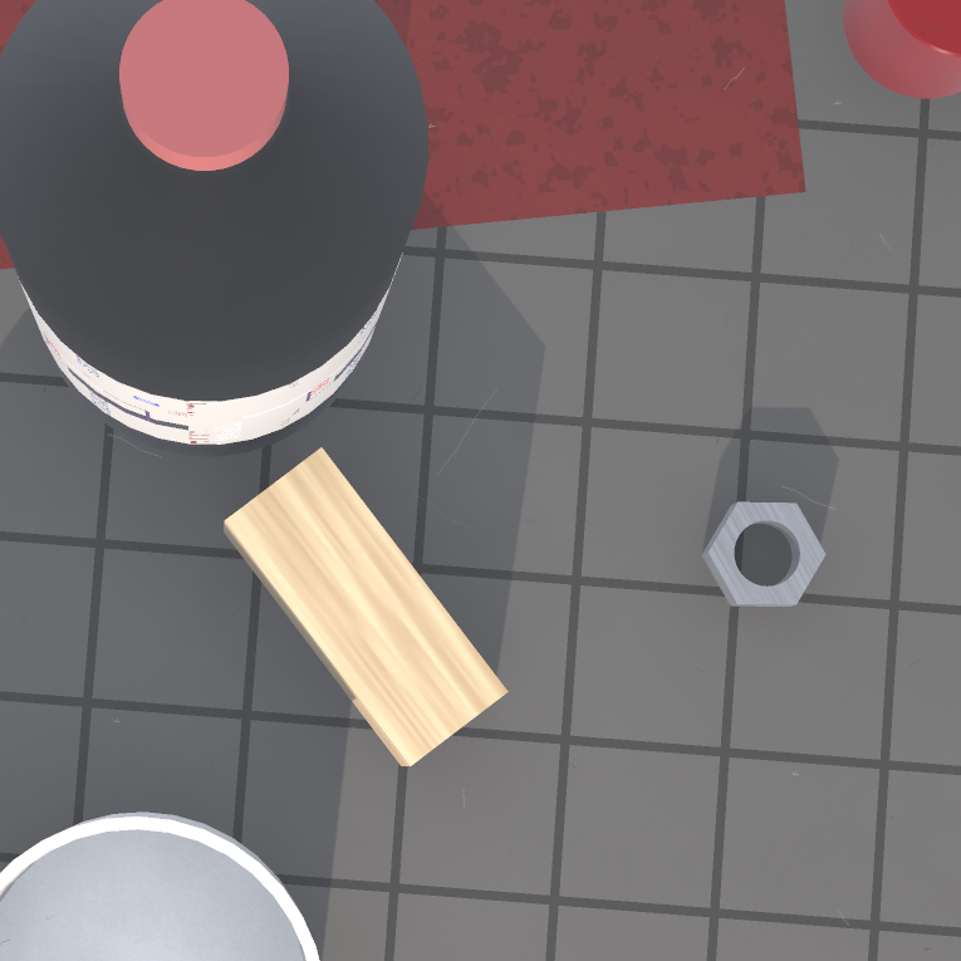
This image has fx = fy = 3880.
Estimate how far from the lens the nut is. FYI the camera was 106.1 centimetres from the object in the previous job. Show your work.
True size ≈ 3.1 cm
Opposite edges: (702, 554), (824, 554)
Apparent size = 824 - 702 = 122 px
Depth = focal length × true size / apparent size = 3880 × 3.1 / 122 = 98.6 cm
